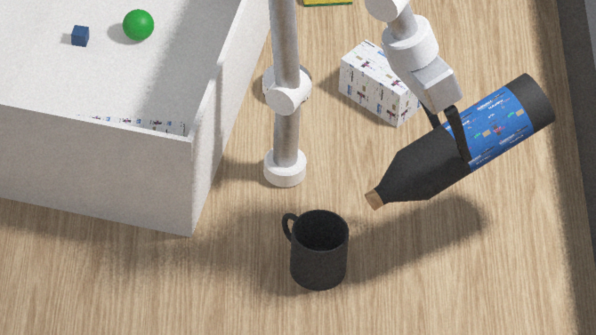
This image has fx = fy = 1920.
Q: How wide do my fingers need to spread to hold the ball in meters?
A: roughly 0.05 meters
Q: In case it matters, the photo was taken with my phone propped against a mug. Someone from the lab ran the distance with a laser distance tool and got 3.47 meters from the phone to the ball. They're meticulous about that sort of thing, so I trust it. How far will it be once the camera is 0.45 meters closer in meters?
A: 3.02 meters
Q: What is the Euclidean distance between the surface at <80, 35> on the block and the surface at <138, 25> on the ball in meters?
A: roughly 0.11 meters
